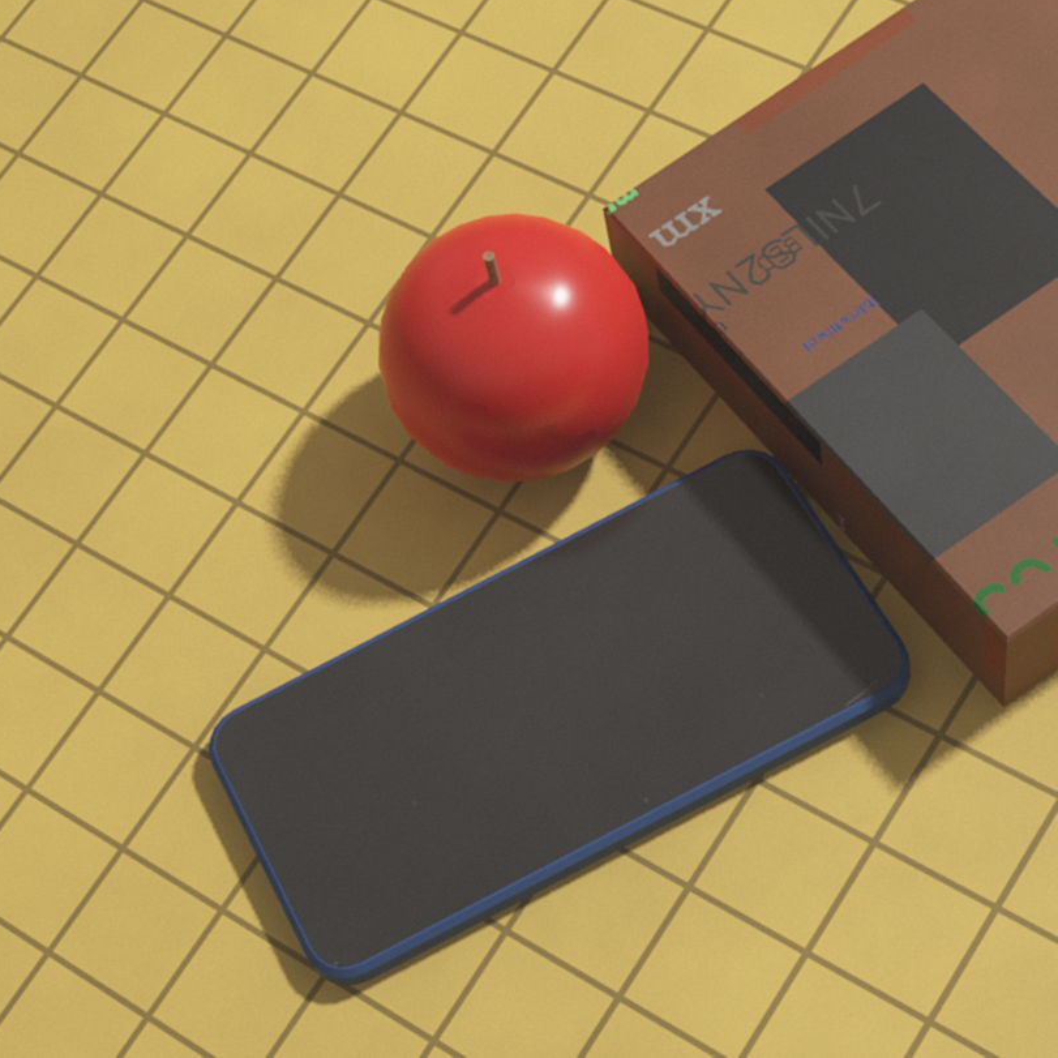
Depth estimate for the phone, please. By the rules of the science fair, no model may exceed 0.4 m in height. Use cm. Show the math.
Physical size ≈ 14.7 cm
Edge pixels: (260, 865), (848, 561)
Size in the image = √((848 − 260)² + (865 − 561)²) = 662 px
Focal length ≈ 2690 px
Distance from the camera = focal length × physical size / size in the image = 2690 × 14.7 / 662 = 59.7 cm
